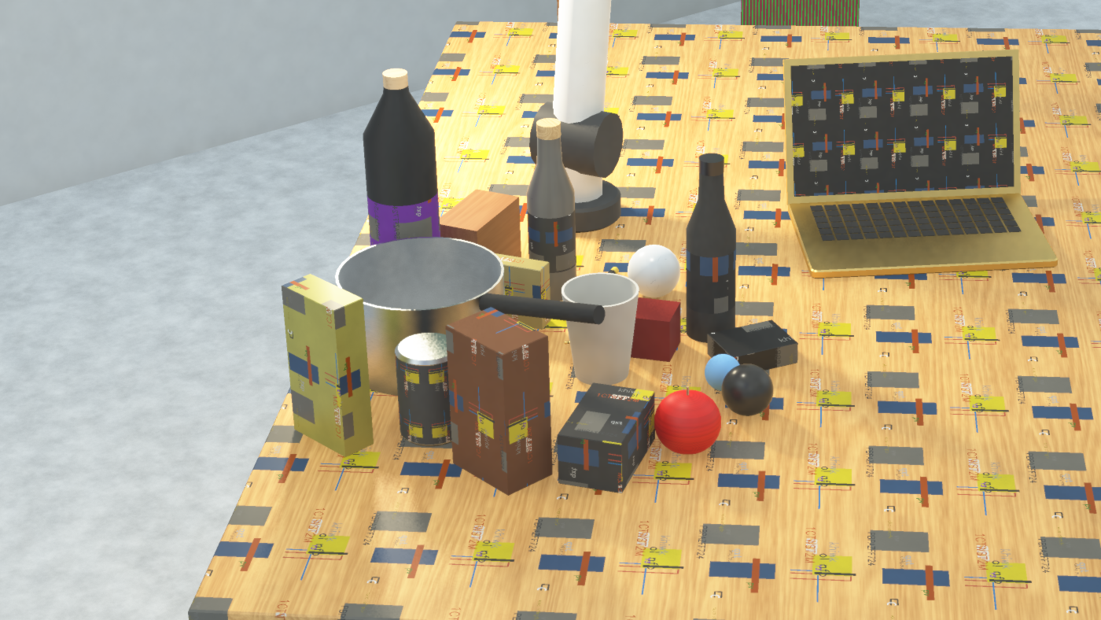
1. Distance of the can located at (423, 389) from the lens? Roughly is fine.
Roughly 2.5 m.
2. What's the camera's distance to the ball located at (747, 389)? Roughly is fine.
I'd estimate 2.5 m.
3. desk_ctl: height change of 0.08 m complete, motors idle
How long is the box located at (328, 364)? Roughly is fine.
I'd say 0.2 m.
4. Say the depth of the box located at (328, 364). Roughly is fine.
I'd say 2.5 m.
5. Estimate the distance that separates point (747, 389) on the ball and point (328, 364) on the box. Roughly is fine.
Straight line: 0.5 m.
